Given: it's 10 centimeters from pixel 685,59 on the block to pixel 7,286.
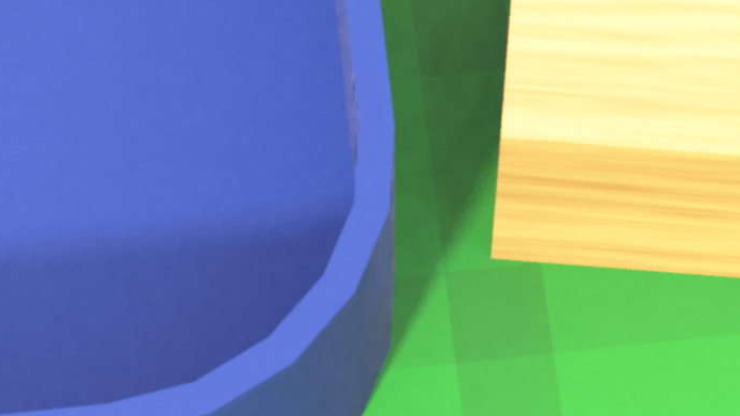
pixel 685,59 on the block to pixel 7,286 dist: 10 centimeters.
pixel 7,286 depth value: 36.6 centimeters.
